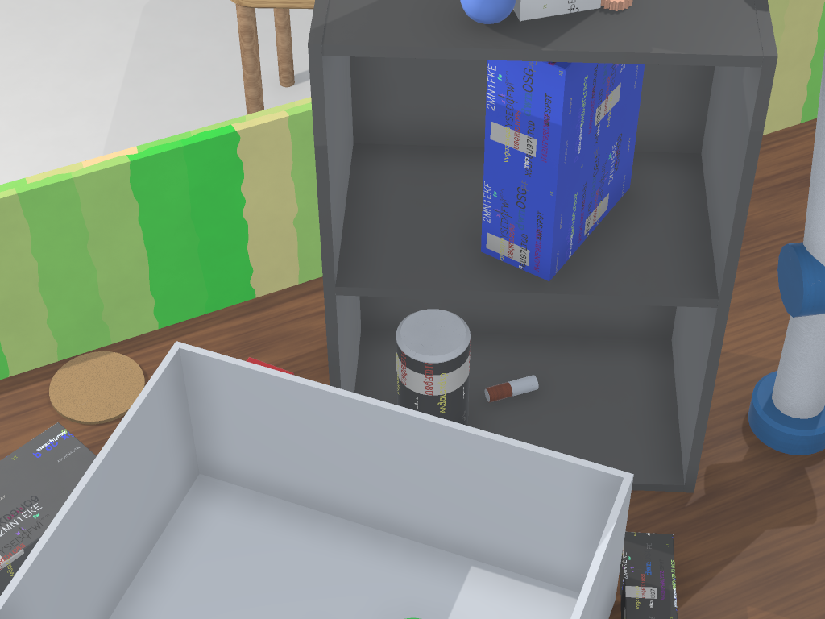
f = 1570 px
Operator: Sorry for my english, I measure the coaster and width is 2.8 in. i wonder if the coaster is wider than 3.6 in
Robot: no
